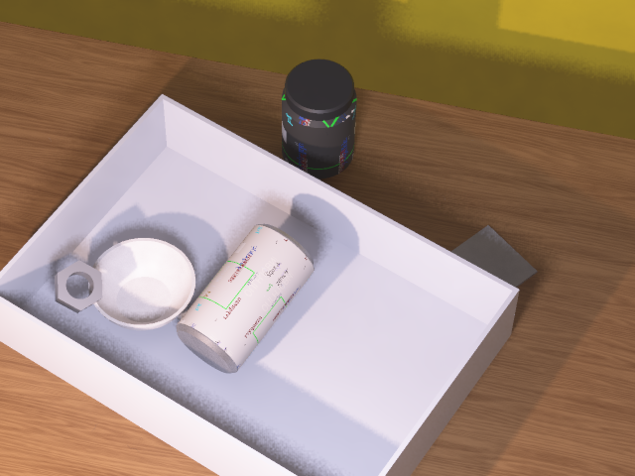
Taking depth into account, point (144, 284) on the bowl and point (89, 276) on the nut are 7 centimetres apart.
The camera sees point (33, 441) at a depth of 167 centimetres.
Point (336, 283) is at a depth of 177 centimetres.
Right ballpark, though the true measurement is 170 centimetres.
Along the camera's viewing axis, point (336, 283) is 170 centimetres out.
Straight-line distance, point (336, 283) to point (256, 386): 12 centimetres.
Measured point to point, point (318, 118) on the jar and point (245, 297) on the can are 18 centimetres apart.
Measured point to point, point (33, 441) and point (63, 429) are 3 centimetres apart.
